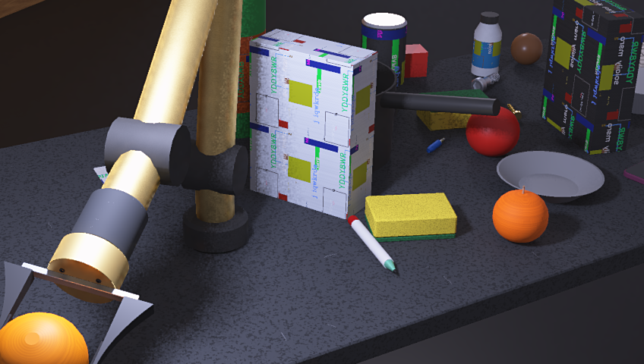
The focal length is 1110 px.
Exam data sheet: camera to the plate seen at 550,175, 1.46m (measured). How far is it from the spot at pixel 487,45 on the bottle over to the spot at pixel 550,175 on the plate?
0.38m
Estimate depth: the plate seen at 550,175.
1.46m
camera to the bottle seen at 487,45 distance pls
1.77m
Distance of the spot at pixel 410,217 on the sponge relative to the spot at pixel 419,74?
0.55m
